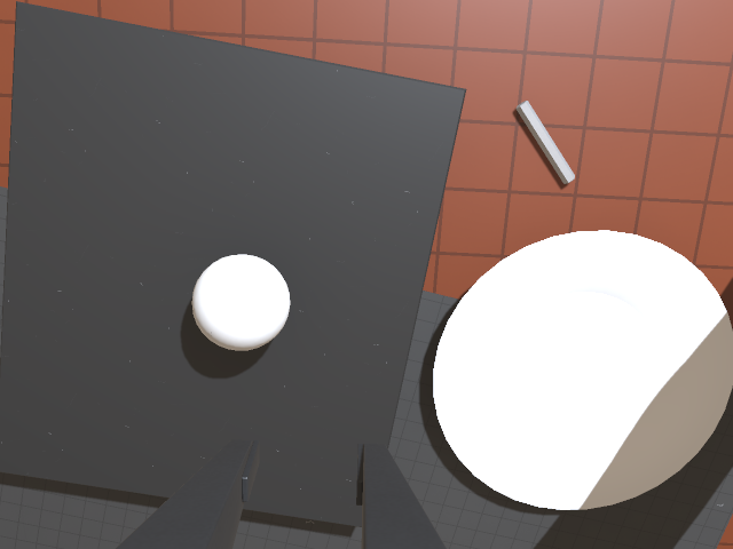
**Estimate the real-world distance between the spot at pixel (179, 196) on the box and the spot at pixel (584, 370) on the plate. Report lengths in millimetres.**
Estimated: 211mm.

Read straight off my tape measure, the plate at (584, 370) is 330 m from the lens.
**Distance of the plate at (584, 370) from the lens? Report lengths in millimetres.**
That 330 m doesn't fit this picture. I'd estimate 330mm.

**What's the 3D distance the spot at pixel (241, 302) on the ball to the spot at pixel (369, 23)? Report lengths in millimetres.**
approx 135mm

